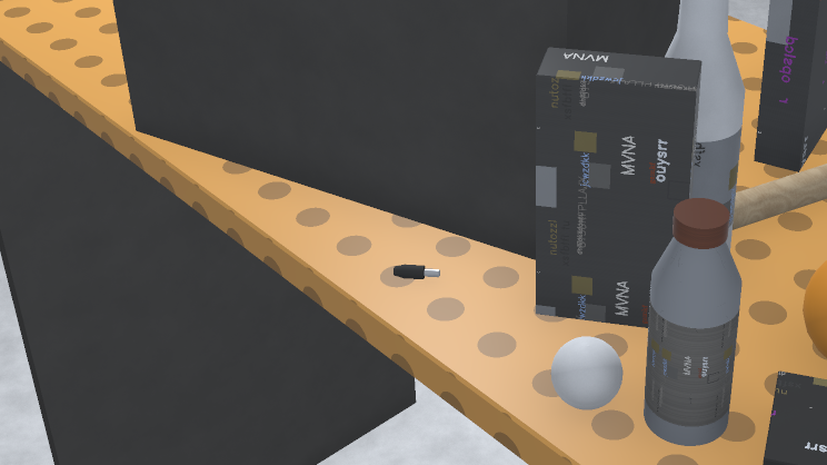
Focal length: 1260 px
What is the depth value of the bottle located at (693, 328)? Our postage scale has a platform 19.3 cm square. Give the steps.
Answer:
True size: about 4.8 cm
Edges: (650, 317), (737, 325)
Apparent size = sqrt((737 - 650)^2 + (325 - 317)^2) = 87 px
Distance = focal length * true size / apparent size = 1260 * 4.8 / 87 = 69.5 cm
